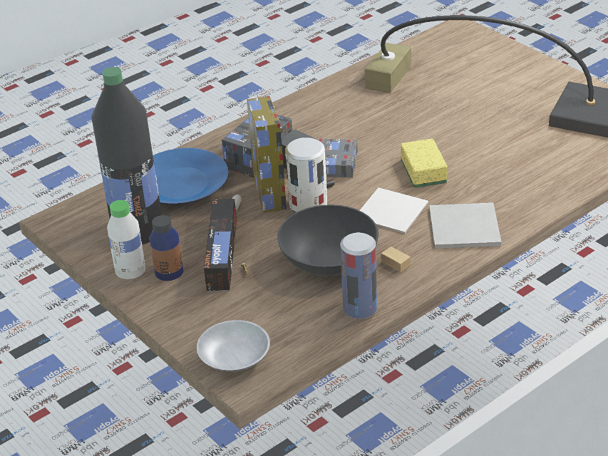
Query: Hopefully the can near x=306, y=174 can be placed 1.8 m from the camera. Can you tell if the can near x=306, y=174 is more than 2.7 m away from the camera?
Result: no
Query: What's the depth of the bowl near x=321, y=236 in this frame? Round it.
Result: Somewhere near 2.1 m.
